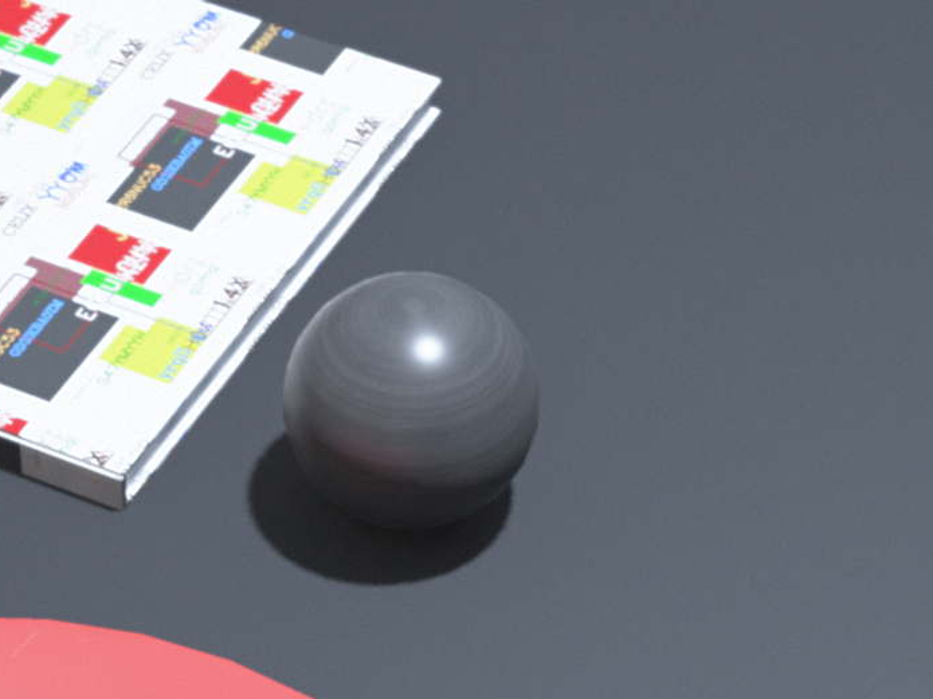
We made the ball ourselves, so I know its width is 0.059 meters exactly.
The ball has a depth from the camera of 0.946 meters.
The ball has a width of 0.059 meters.
